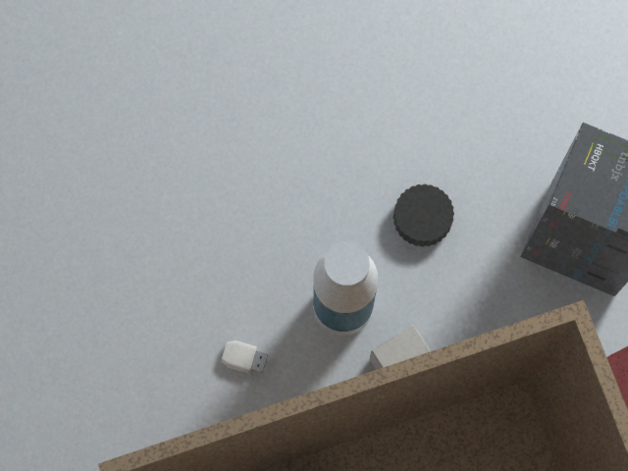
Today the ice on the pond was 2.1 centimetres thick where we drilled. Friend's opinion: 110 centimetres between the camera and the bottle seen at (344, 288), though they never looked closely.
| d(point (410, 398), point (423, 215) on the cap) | 18.7 centimetres |
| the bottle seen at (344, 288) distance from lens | 96.6 centimetres |
